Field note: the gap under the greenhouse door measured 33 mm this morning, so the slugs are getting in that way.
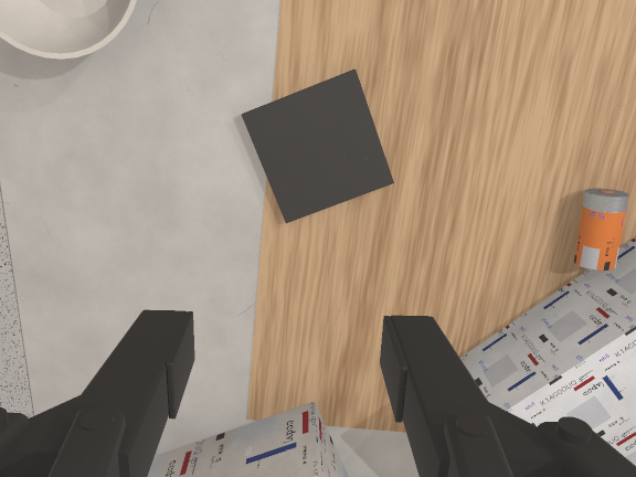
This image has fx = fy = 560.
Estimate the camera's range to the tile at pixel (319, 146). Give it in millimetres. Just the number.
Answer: 360
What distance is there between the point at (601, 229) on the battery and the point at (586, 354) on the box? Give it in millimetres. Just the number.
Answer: 84
